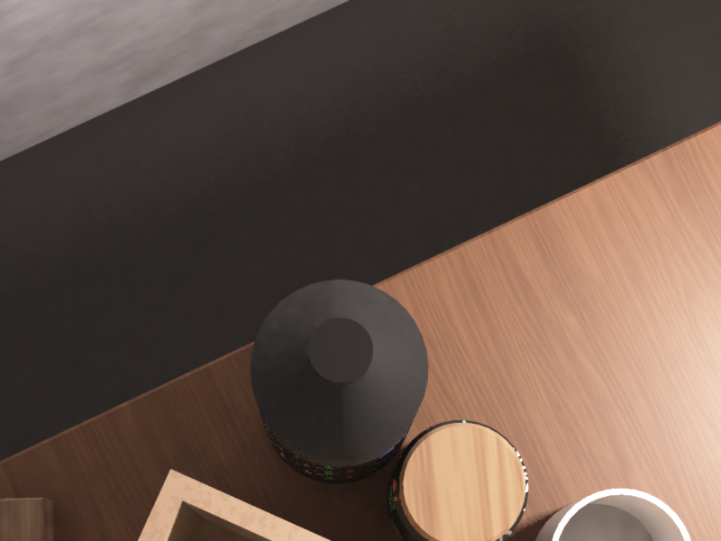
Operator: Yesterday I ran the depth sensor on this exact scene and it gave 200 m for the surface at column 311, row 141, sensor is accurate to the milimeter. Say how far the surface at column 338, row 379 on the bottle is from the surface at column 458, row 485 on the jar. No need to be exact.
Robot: Around 18cm
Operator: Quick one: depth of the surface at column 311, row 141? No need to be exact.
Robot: Roughly 203cm. The 200 m figure must have the wrong number or unit.
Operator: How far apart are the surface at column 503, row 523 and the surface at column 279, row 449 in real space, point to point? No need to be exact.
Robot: Around 14cm
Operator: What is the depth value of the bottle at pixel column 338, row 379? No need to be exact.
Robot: Around 107cm
